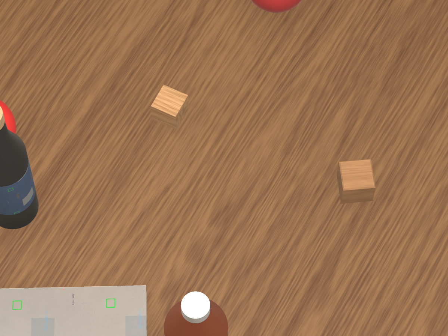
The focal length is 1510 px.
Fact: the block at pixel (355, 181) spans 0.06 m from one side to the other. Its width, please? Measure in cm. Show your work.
True size = 6.0 cm (from the question)
So the width is 6.0 cm.
